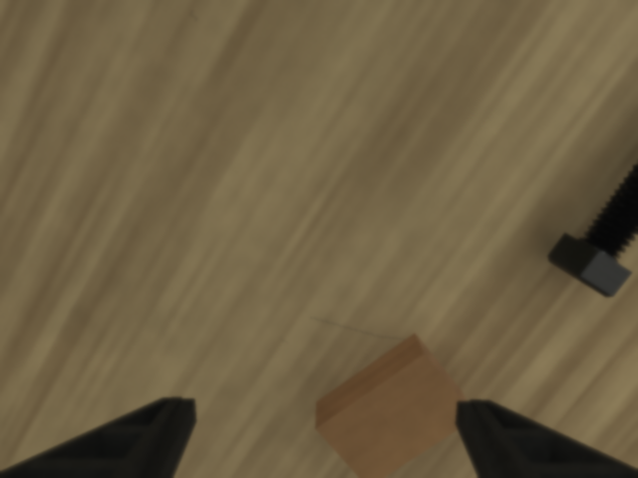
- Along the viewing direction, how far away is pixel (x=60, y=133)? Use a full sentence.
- The camera is separated from pixel (x=60, y=133) by 3.6 inches.
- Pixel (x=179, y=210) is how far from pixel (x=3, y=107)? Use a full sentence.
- The segment joining pixel (x=3, y=107) and pixel (x=179, y=210) has a length of 1.4 inches.
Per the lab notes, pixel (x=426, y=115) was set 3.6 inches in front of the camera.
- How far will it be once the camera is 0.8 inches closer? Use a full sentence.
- It works out to 2.8 inches.
